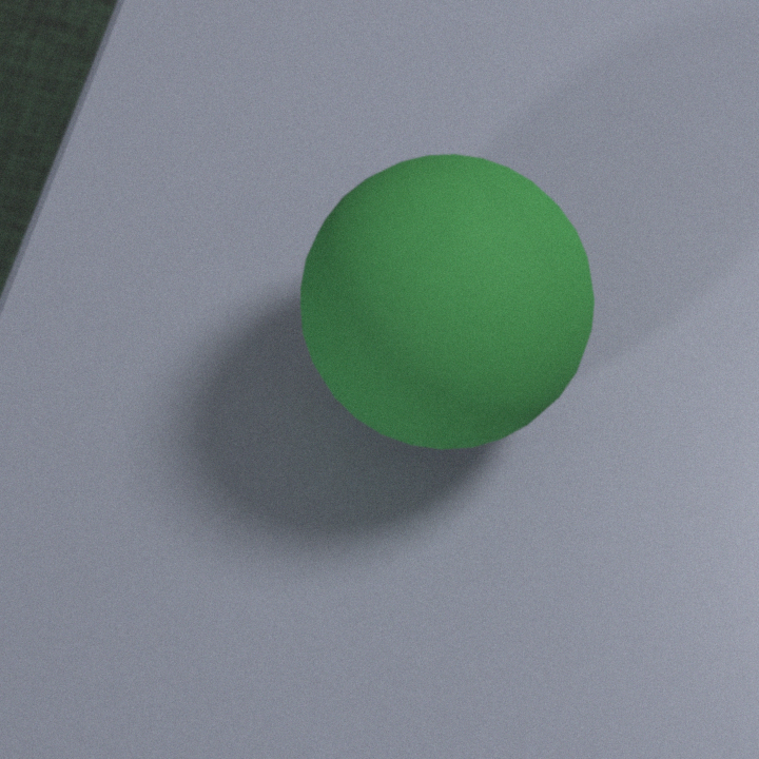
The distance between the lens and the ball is 33 centimeters.
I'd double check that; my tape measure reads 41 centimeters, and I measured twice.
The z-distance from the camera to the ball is 41 centimeters.
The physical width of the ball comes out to 7 centimeters.
